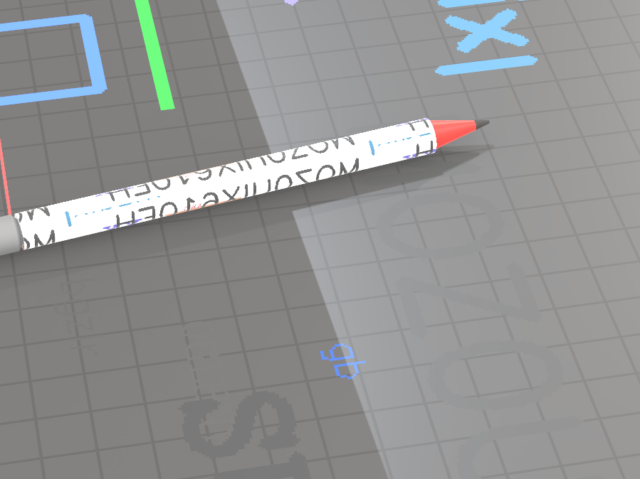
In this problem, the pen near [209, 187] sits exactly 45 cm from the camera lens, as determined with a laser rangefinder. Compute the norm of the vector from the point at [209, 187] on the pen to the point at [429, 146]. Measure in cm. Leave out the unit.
4.7
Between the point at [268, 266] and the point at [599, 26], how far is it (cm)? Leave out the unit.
10.7
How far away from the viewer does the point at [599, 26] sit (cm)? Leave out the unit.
50.1
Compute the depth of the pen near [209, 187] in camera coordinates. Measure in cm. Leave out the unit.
45
